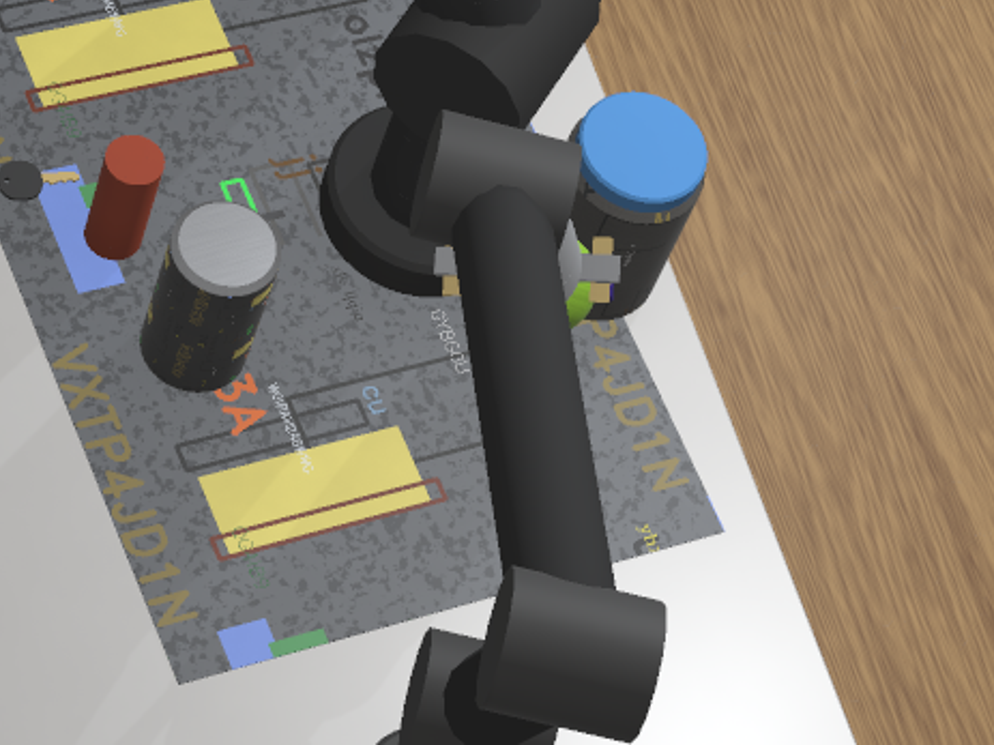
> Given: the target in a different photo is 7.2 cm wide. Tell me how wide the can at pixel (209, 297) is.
6 cm
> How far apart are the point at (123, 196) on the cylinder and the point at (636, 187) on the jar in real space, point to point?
31 cm
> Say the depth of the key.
254 cm
